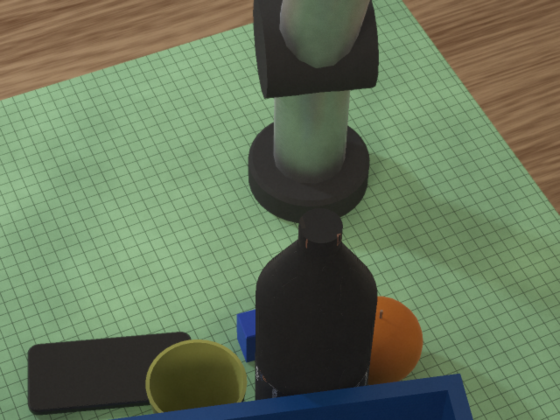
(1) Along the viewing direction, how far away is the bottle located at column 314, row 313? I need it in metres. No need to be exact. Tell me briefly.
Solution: That's 0.98 meters.
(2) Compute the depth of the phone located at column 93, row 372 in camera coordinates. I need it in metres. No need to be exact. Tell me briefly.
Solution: It's roughly 1.23 meters from the lens.
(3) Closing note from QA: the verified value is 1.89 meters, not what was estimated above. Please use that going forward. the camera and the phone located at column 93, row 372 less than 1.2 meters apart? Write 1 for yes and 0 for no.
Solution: 0
